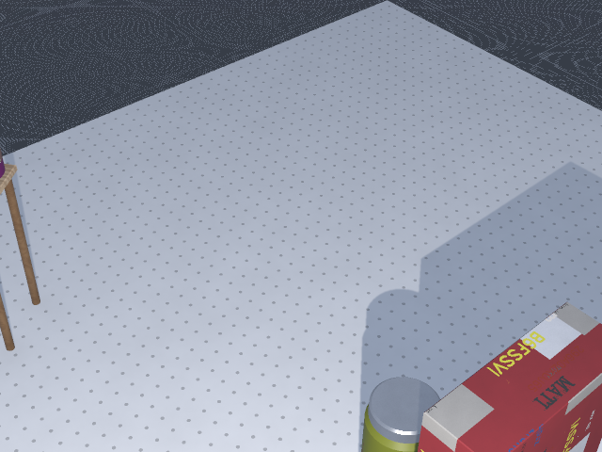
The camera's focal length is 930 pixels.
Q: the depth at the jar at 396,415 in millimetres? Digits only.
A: 753
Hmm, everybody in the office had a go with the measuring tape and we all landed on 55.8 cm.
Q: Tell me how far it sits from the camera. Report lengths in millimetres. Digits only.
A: 558
